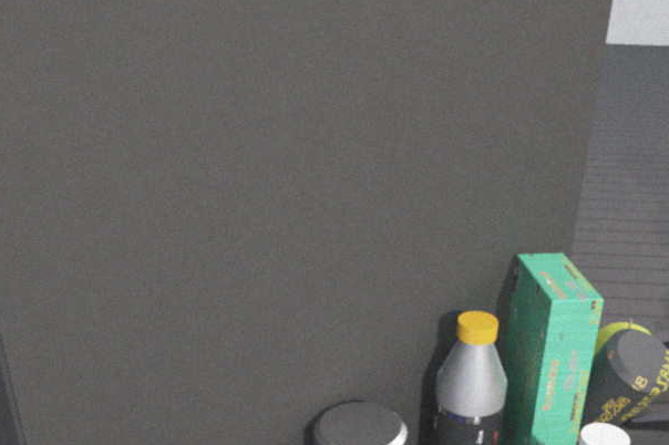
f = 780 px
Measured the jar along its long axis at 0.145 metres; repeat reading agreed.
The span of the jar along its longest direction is 0.145 metres.
